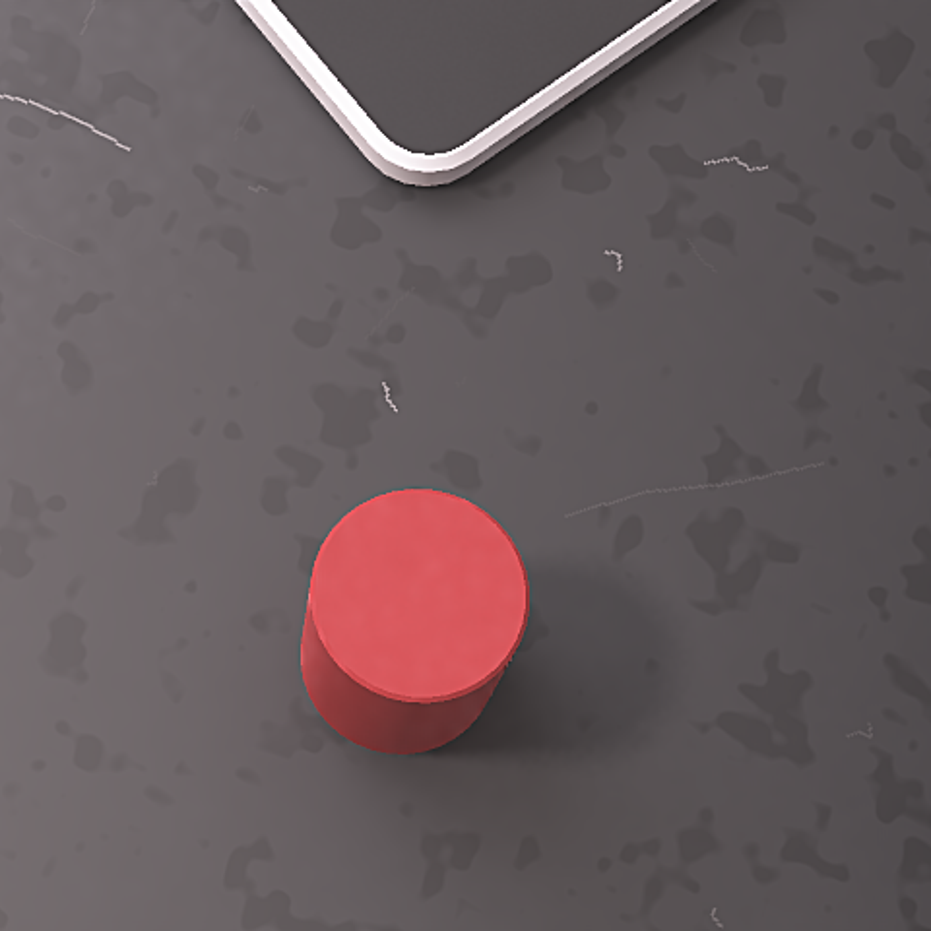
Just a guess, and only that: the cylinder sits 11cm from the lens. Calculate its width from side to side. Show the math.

Depth ≈ 28.5 cm
Edge pixels: (307, 604), (519, 640)
Apparent span = √((519 - 307)² + (640 - 604)²) = 215 px
Focal length ≈ 2280 px
Real span = depth × apparent span / focal length = 28.5 × 215 / 2280 = 2.7 cm
